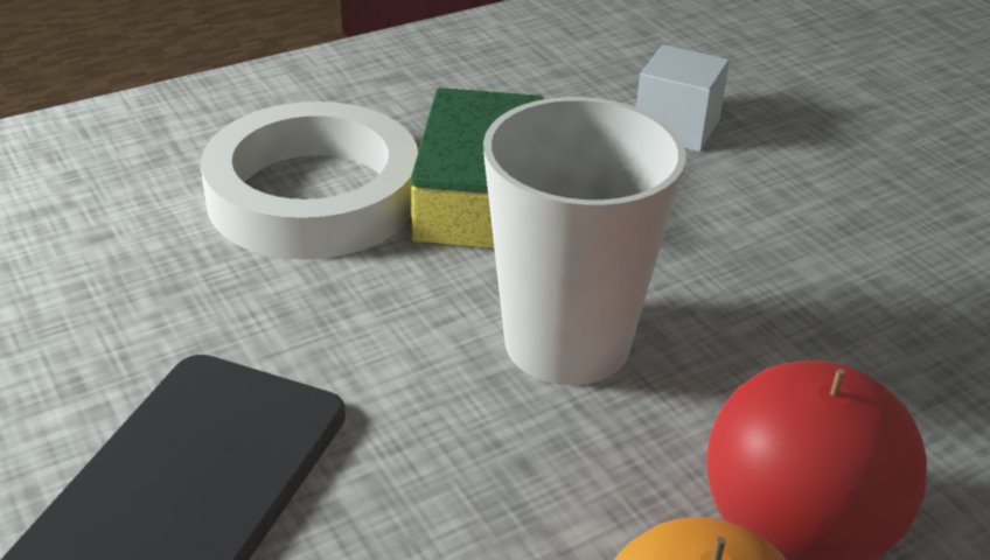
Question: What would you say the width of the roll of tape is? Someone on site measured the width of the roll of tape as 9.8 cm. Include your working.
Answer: True size: about 9.8 cm (from the question)
There's nothing to calculate: the width is 9.8 cm.
